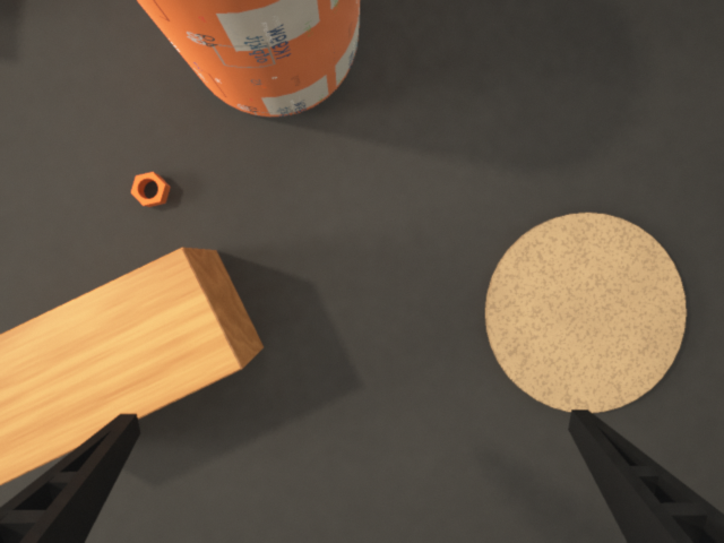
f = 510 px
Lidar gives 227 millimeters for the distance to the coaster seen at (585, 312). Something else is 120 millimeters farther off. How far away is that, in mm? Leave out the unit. 347
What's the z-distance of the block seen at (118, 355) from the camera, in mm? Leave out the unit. 180
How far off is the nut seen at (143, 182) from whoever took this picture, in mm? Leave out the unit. 221
